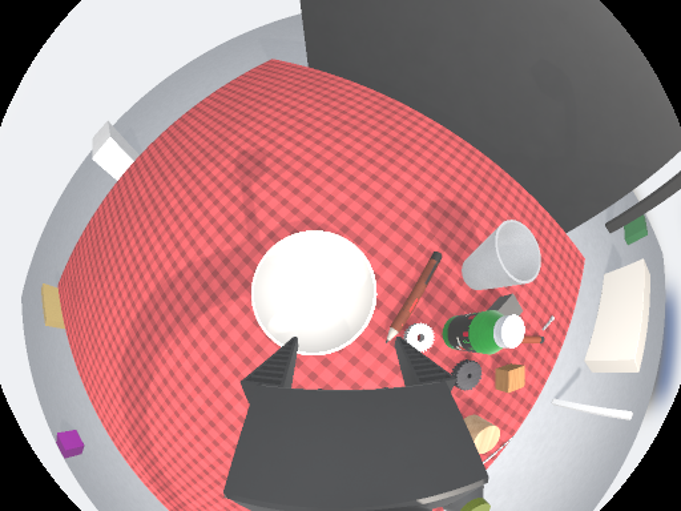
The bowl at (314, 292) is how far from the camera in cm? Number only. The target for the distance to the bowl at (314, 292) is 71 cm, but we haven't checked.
27.7
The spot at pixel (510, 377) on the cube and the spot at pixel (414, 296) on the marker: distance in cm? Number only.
18
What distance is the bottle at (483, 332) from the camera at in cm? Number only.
17.5
